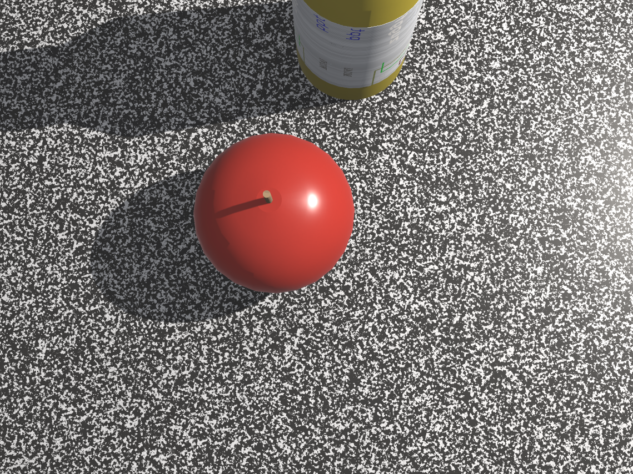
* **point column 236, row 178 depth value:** 0.23 metres
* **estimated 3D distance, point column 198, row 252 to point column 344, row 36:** 0.111 metres
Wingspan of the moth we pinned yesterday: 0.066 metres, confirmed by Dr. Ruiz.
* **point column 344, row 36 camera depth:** 0.228 metres
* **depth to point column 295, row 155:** 0.234 metres
